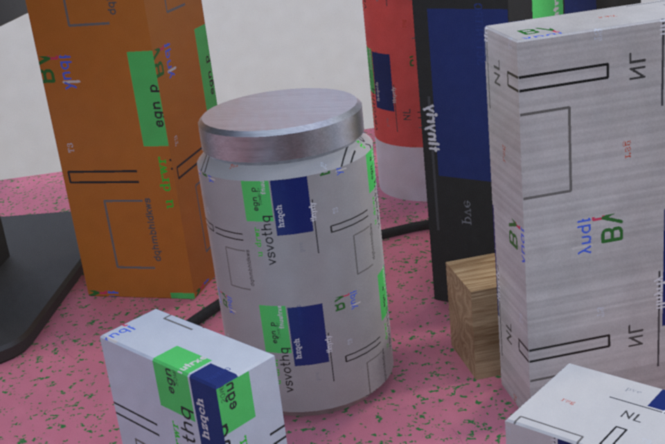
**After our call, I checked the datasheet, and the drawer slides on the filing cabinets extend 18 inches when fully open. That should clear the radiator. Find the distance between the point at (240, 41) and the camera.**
126.5 inches

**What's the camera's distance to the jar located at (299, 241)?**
16.5 inches

